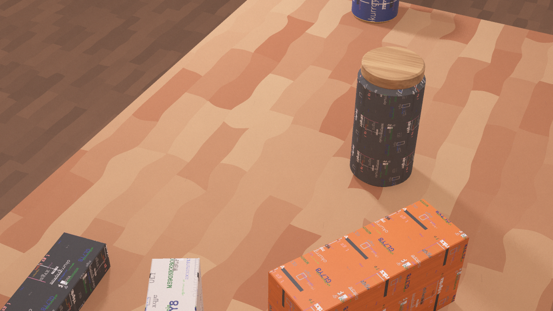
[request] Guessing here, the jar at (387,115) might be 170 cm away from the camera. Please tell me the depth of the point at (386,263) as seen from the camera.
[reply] It's about 67.4 cm away.
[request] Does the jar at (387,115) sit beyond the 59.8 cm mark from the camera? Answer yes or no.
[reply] yes
